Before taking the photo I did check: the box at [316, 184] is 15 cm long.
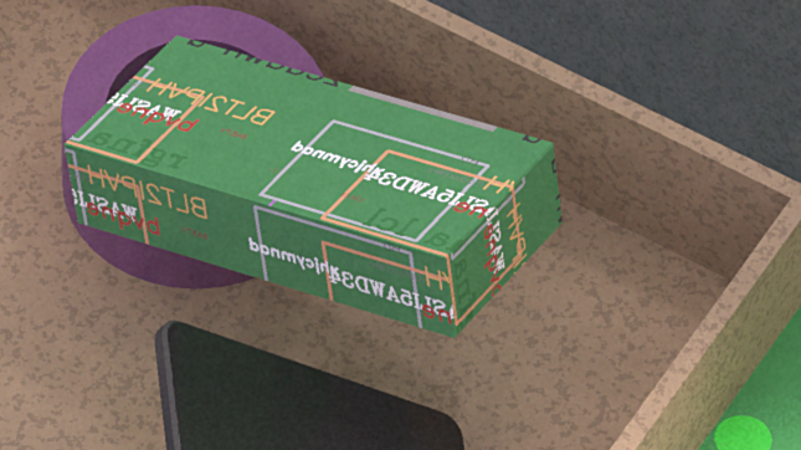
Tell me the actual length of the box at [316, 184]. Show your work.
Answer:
Real size ≈ 15.0 cm (given)
Answer: 15.0 cm
